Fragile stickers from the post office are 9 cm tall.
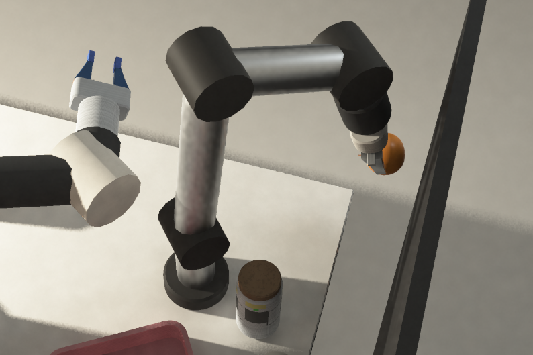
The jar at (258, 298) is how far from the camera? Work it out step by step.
Physical size: about 6.8 cm
Opposite edges: (236, 299), (281, 299)
Size in pixels = 281 - 236 = 45 px
Focal length: about 980 px
Depth = focal length * physical size / size in pixels = 980 * 6.8 / 45 = 148.1 cm
